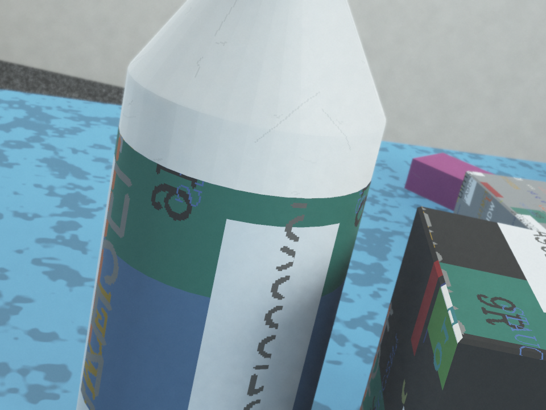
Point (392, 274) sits 366 mm from the camera.
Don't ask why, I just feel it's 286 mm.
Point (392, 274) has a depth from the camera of 366 mm.
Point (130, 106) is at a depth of 190 mm.
